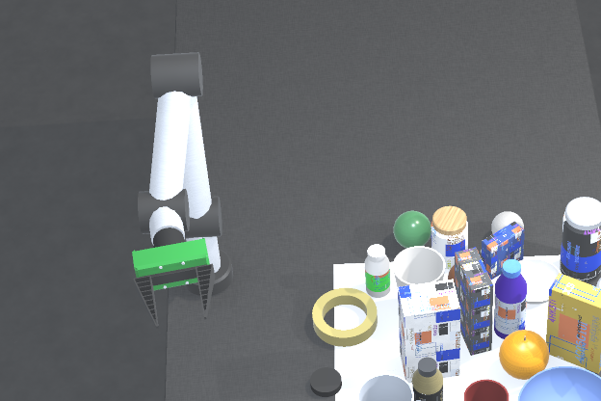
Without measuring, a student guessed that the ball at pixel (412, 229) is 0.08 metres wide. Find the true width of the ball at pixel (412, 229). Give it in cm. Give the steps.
Distance ≈ 303.9 cm
Endpoints: (394, 229), (431, 229)
Apparent size = 431 - 394 = 37 px
Focal length ≈ 1760 px
Physical size = distance * apparent size / focal length = 303.9 * 37 / 1760 = 6.4 cm
